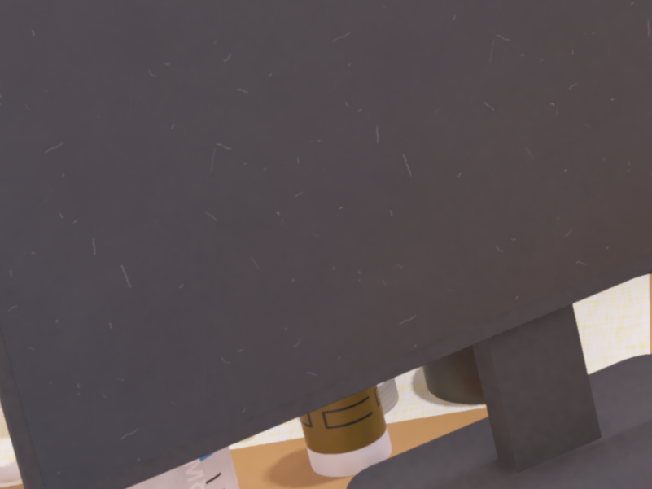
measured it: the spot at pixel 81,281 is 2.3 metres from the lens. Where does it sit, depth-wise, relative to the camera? 2.3 metres
